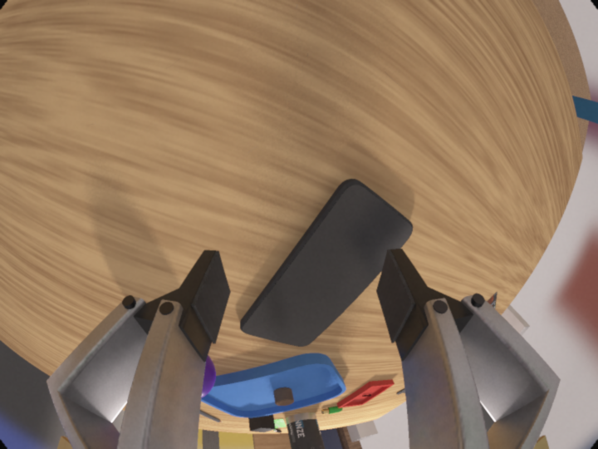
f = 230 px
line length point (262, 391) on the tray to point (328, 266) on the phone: 228 millimetres
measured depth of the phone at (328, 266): 158 millimetres
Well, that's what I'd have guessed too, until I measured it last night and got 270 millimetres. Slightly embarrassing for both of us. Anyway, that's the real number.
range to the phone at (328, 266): 270 millimetres
